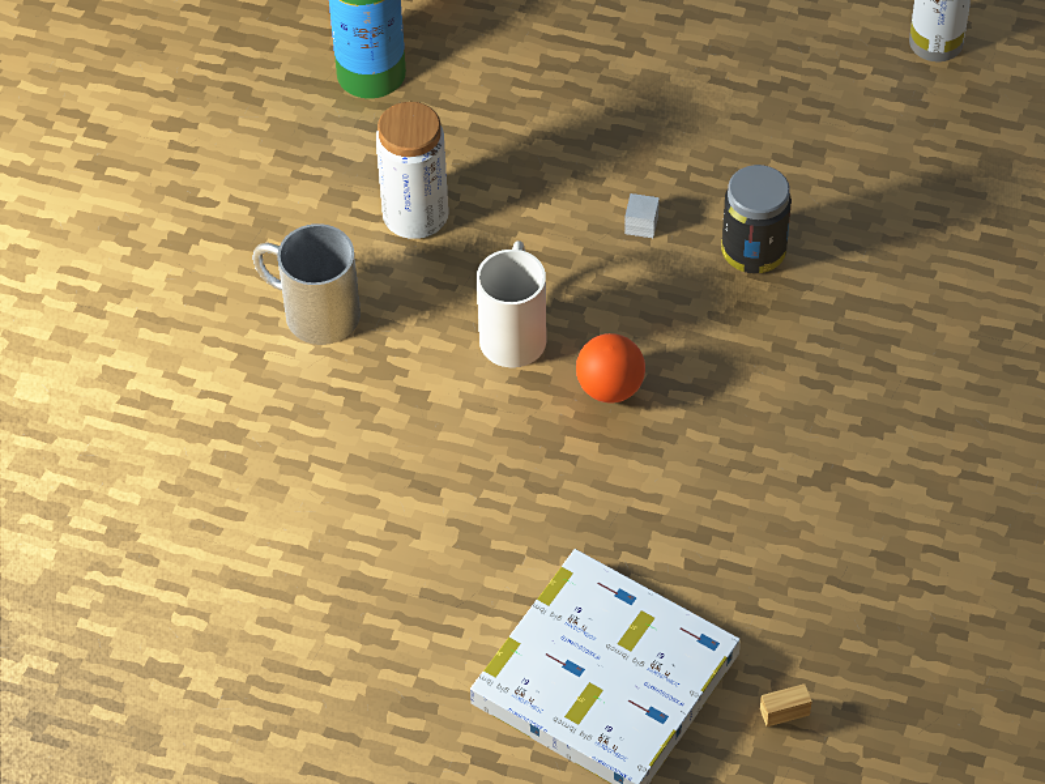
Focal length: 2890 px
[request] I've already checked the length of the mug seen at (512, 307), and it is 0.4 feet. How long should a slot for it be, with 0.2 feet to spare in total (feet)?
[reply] That comes to 0.6 feet.
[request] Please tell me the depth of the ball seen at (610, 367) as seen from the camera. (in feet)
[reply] Depth: 9.5 feet.
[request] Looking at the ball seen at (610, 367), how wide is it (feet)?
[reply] 0.2 feet
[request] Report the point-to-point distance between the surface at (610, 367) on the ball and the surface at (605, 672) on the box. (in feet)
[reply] Straight line: 1.1 feet.
